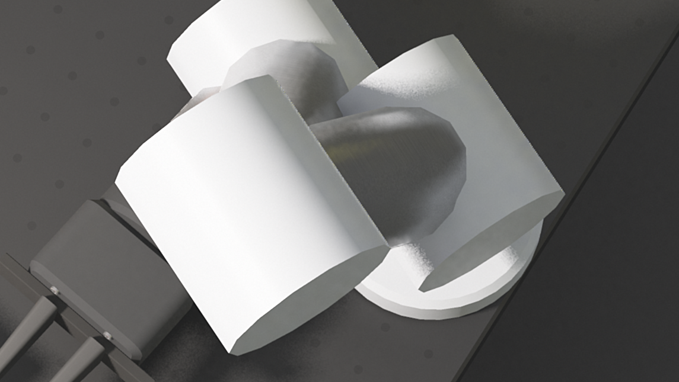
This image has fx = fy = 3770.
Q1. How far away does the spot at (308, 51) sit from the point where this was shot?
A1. I'd say 1.84 m.

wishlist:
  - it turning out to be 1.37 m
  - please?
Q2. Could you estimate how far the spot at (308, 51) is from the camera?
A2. 1.84 m or so.

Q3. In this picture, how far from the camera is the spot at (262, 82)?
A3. Approximately 1.67 m.

